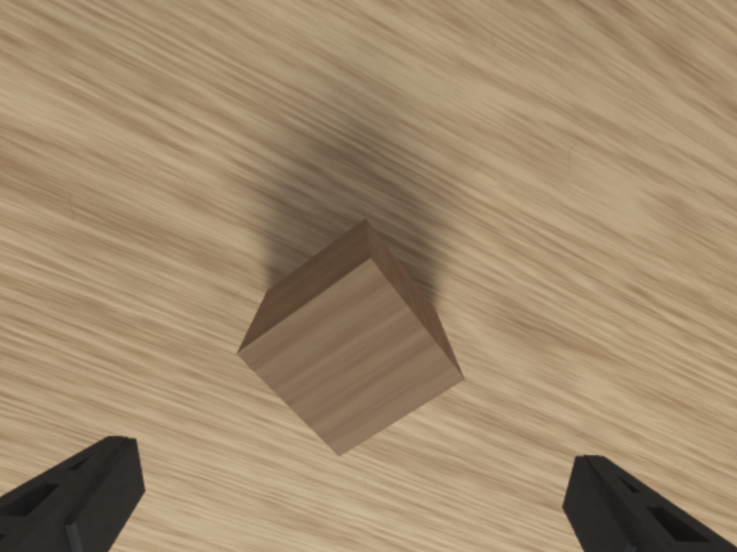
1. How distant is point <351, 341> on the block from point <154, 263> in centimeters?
9 cm
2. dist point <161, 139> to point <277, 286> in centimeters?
6.4 cm
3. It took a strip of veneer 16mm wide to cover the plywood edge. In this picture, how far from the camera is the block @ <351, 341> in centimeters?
12.7 cm
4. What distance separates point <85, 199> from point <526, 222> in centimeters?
16.2 cm
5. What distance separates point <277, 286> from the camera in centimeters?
16.6 cm
